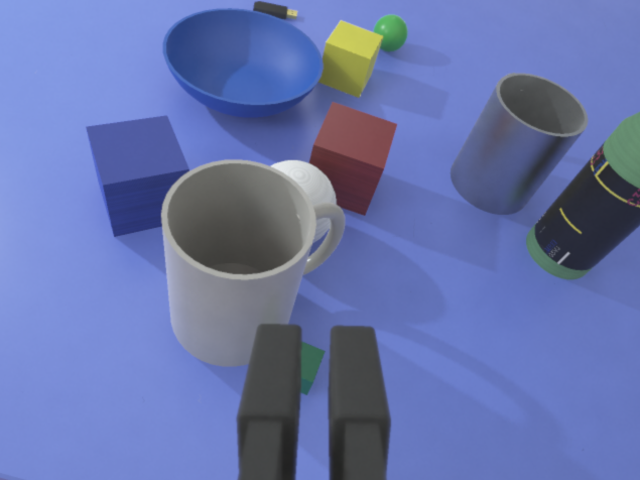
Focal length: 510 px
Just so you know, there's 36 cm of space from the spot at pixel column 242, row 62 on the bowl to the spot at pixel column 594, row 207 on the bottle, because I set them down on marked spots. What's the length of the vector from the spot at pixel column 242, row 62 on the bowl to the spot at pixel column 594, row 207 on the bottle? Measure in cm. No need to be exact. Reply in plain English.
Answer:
A string stretched from the spot at pixel column 242, row 62 on the bowl to the spot at pixel column 594, row 207 on the bottle would measure 36 cm.
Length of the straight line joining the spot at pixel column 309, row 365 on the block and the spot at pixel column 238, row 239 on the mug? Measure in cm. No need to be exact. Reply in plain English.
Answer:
The spot at pixel column 309, row 365 on the block and the spot at pixel column 238, row 239 on the mug are 10 cm apart.
